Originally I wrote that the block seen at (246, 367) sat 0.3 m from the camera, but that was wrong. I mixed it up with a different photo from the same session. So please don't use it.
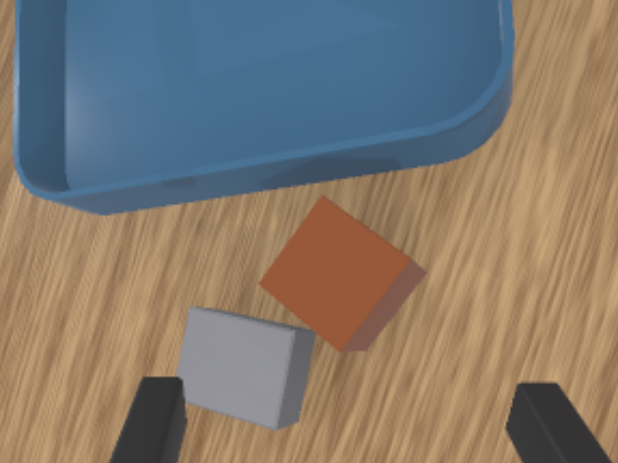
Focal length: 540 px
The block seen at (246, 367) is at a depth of 0.184 m.
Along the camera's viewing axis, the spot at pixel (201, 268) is 0.225 m out.
